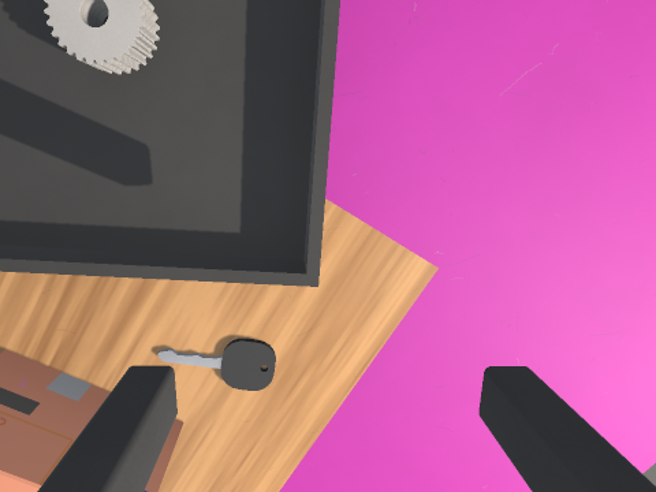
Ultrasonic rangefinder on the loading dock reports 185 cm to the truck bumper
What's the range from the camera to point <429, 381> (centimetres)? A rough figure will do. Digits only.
22
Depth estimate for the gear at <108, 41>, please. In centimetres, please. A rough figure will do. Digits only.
14
